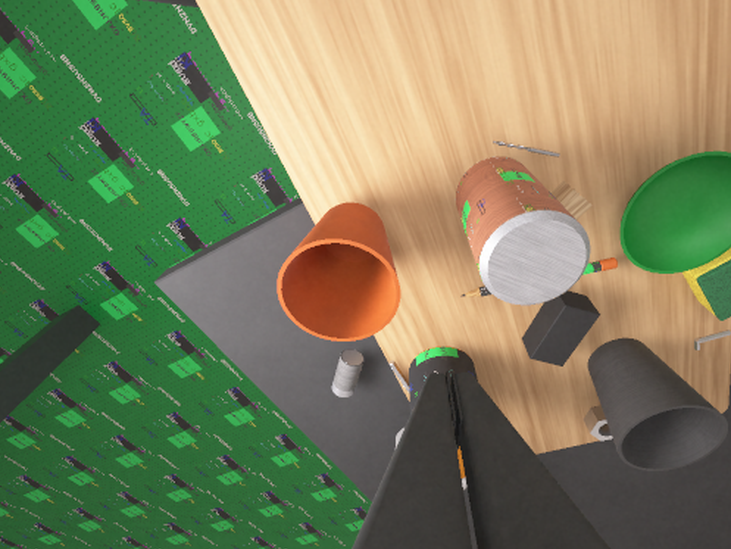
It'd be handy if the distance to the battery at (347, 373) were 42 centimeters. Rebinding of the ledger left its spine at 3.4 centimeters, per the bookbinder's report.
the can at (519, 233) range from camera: 22 centimeters
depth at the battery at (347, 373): 42.2 centimeters
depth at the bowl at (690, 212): 32.4 centimeters
